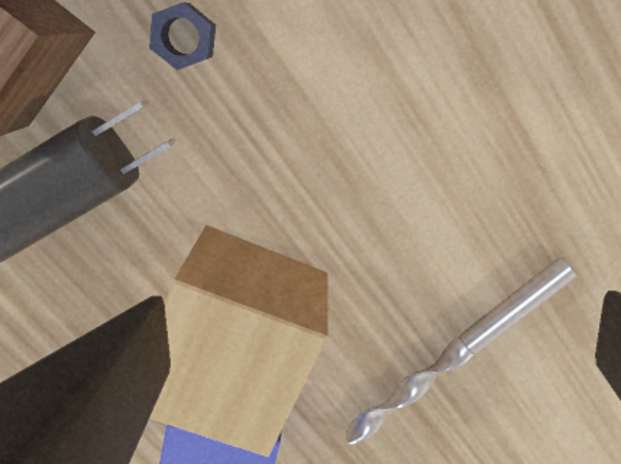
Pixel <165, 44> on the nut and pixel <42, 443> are 12 centimeters apart.
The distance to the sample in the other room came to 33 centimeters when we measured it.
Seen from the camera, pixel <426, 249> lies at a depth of 19.4 centimeters.
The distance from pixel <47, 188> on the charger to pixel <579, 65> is 15.8 centimeters.
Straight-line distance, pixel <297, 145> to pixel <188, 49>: 4.2 centimeters.
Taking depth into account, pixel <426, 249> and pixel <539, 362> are 6.2 centimeters apart.
